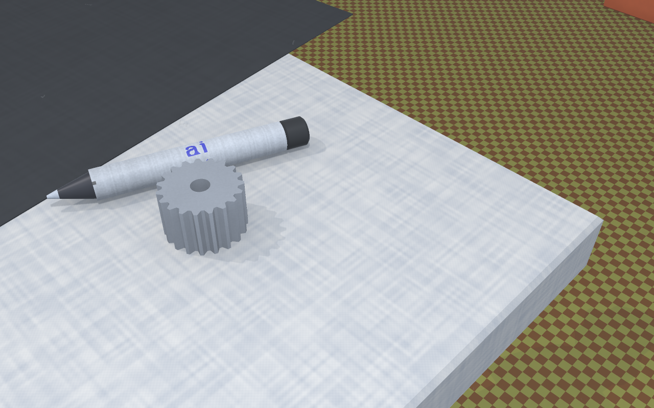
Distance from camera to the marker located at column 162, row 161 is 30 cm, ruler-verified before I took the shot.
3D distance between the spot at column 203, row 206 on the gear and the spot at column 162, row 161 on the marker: 5 cm
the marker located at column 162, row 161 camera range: 30 cm
